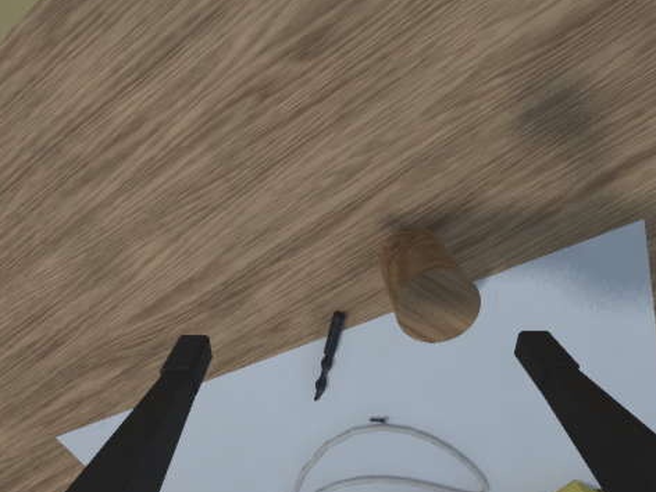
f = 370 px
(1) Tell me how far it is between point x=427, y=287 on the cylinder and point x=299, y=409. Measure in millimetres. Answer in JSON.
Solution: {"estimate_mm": 218}
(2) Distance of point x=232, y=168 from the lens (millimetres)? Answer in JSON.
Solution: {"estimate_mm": 276}
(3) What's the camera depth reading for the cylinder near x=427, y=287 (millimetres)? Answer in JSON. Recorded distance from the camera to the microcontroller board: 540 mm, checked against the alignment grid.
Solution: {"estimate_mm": 229}
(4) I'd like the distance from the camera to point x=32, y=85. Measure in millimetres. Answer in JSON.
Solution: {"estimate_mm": 250}
